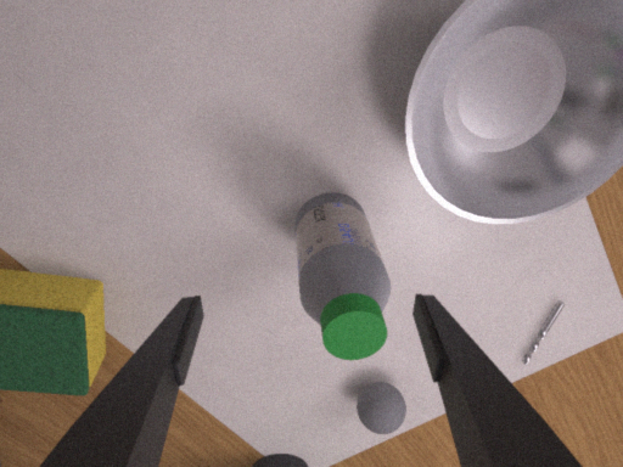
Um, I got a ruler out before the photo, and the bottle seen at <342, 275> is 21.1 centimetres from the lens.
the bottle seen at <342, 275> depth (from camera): 21.1 centimetres
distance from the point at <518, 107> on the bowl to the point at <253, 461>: 37.4 centimetres
